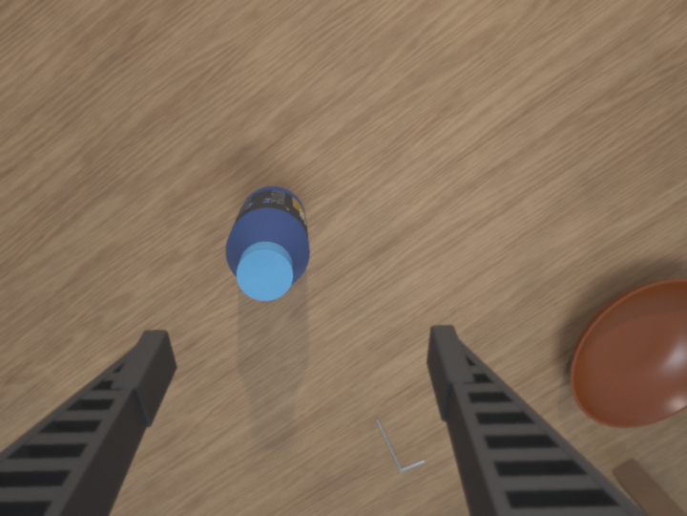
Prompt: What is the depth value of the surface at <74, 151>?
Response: ~30.4 cm

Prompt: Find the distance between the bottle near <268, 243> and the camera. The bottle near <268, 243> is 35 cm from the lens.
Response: 35 cm

